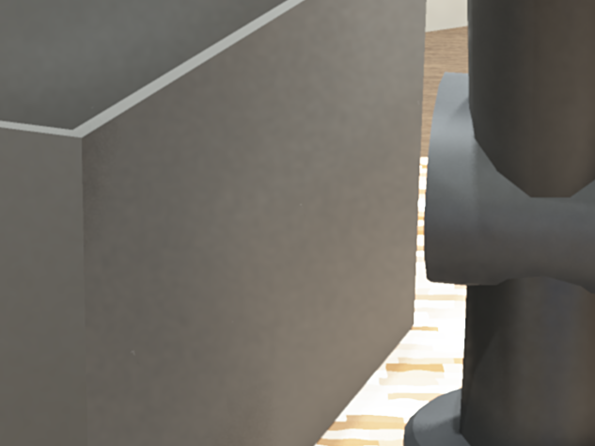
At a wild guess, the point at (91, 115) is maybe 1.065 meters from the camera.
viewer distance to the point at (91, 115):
1.11 meters.
